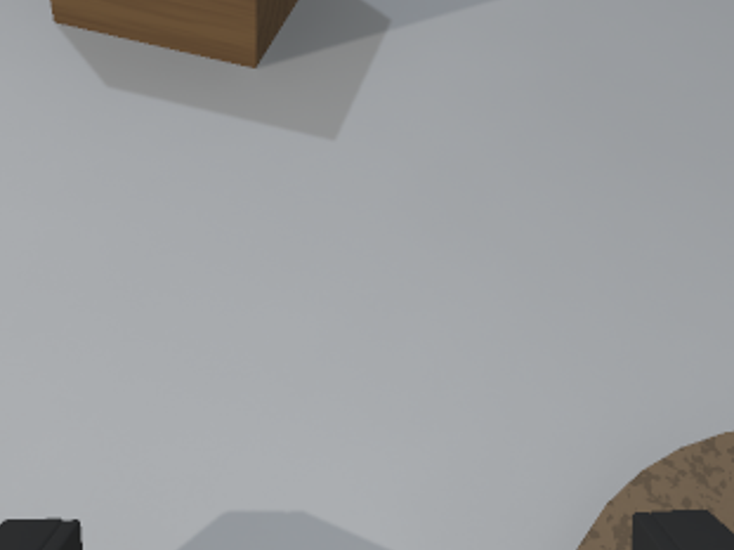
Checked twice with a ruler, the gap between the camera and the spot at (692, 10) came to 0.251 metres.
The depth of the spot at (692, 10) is 0.251 metres.
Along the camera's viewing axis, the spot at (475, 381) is 0.154 metres out.
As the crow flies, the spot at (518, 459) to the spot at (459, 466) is 0.01 metres.
